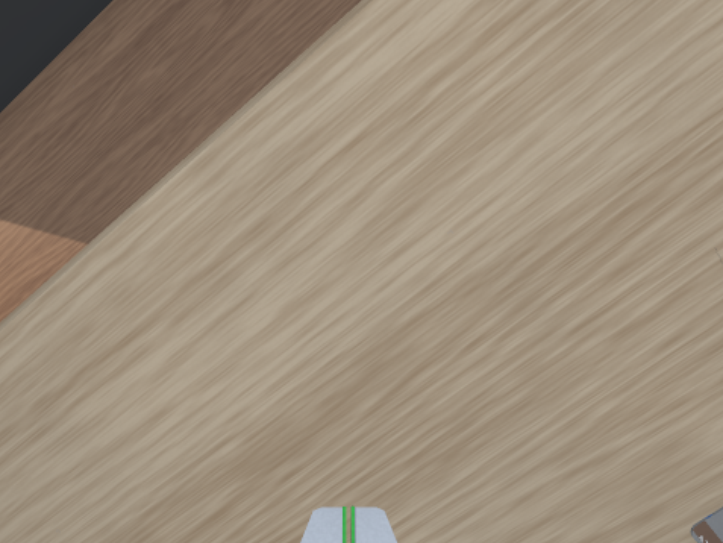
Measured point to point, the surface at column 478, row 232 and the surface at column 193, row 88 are 73.4 cm apart.
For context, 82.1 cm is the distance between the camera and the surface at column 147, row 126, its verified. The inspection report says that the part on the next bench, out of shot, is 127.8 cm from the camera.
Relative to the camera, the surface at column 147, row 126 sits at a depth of 82.1 cm.
